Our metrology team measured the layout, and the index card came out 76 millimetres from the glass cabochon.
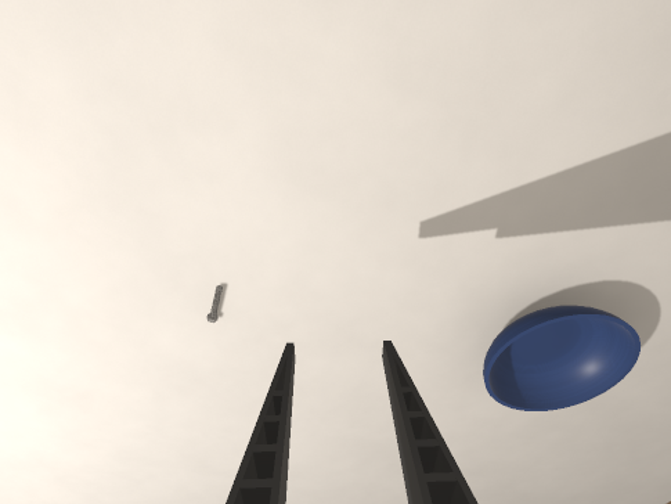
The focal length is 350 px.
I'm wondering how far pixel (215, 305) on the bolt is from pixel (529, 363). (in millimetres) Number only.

227

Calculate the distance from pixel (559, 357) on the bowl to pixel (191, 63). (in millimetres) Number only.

295

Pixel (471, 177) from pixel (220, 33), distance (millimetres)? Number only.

135

